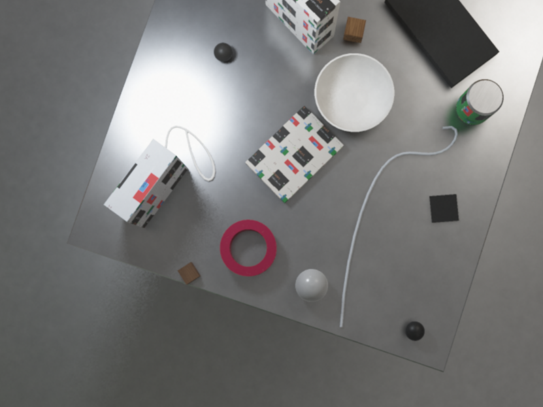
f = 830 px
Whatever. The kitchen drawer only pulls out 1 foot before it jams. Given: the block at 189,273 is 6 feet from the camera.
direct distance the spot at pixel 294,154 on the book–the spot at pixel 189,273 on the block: 1 foot
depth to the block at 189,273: 6 feet
